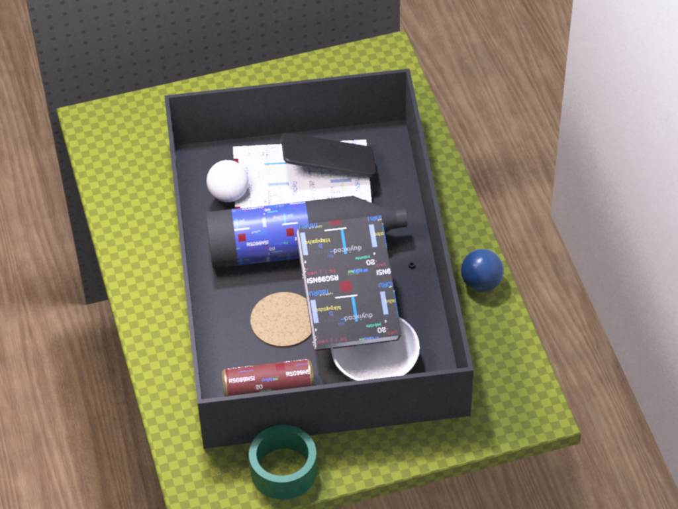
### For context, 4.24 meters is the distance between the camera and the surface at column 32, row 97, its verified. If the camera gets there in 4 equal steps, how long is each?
It works out to 1.06 meters.

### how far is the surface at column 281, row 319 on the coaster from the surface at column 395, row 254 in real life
I get 0.22 meters.

